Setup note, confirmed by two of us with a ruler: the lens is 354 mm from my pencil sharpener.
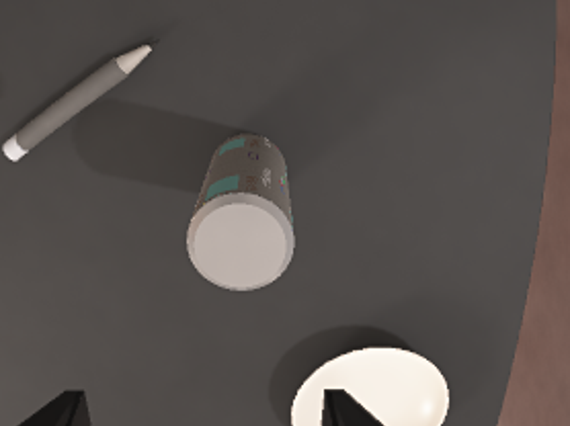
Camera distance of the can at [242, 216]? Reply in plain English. The camera sees the can at [242, 216] at a depth of 261 mm.
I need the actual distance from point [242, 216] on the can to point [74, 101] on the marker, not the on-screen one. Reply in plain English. As the crow flies, point [242, 216] on the can to point [74, 101] on the marker is 172 mm.
